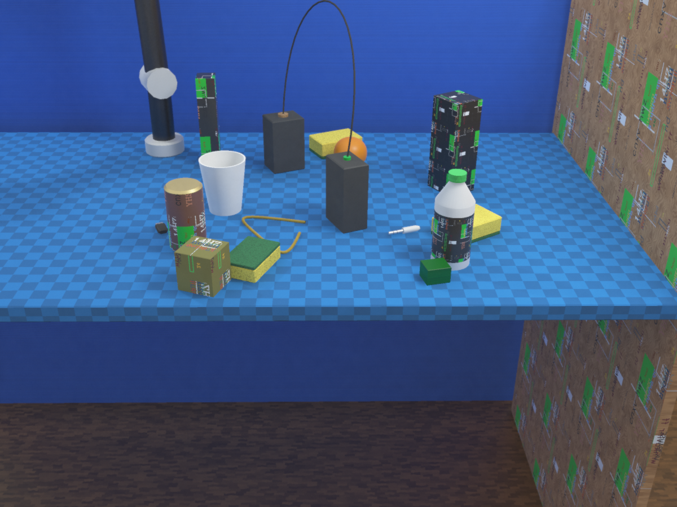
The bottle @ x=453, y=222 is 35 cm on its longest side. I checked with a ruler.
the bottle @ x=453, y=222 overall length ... 35 cm.
